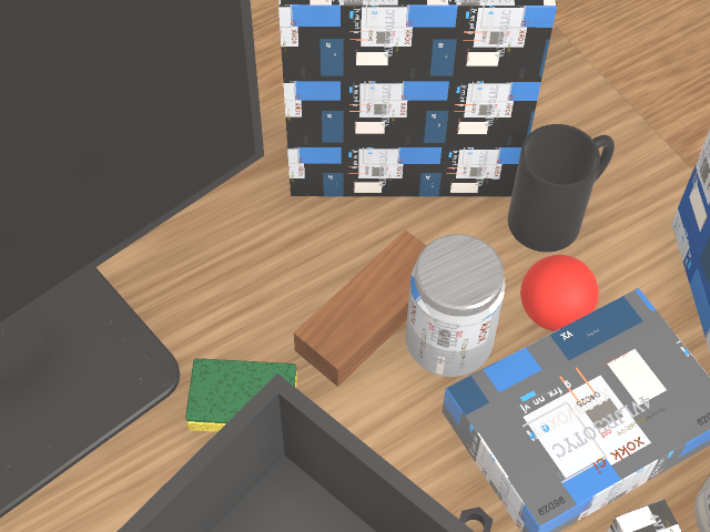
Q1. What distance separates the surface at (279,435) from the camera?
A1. 38.3 inches

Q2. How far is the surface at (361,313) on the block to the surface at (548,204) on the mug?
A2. 7.4 inches

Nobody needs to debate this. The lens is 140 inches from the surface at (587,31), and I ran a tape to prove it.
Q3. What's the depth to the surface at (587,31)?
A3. 140 inches

